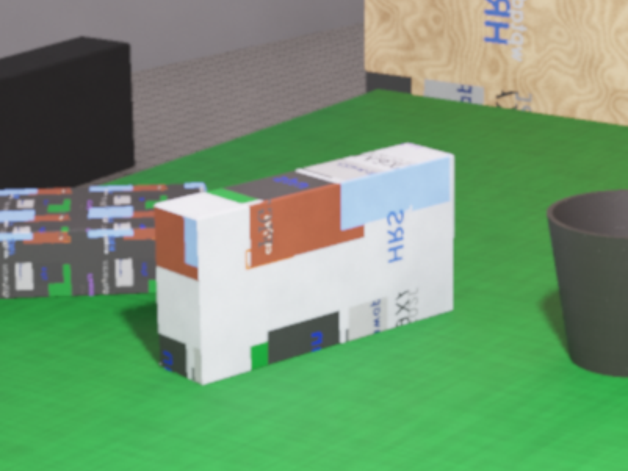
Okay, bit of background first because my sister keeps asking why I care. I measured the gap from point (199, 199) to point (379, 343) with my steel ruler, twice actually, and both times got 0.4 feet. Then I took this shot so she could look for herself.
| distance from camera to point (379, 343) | 3.8 feet |
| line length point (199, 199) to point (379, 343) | 0.4 feet |
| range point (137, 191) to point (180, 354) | 0.7 feet |
